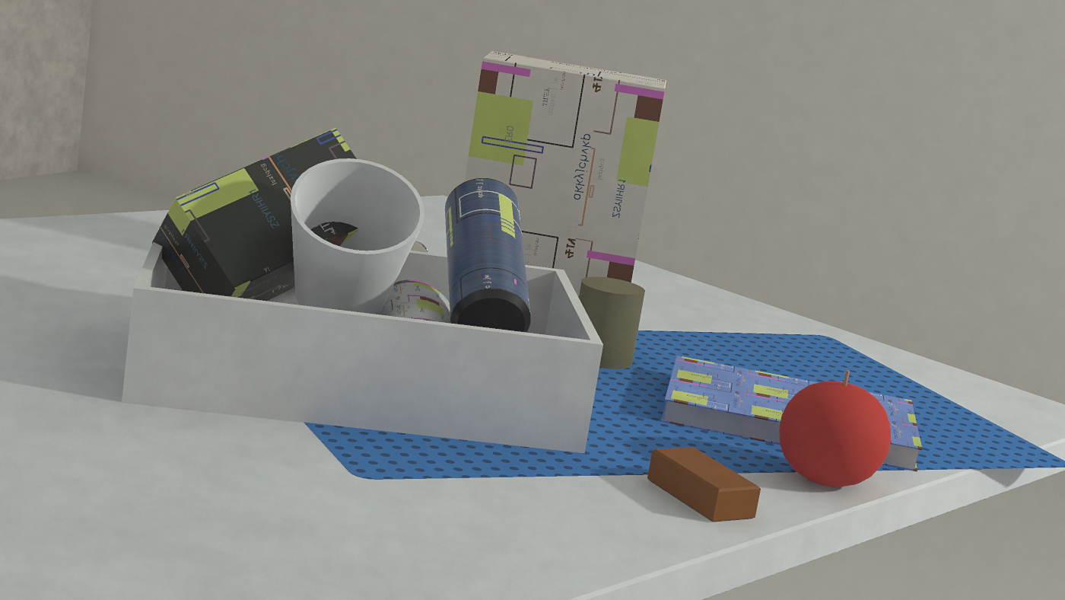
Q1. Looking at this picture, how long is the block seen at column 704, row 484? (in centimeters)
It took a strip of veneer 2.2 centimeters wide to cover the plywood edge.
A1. 7.8 centimeters

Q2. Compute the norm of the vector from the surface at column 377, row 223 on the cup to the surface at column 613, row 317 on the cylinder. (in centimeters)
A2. 23.2 centimeters

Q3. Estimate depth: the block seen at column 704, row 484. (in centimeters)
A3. 107.4 centimeters

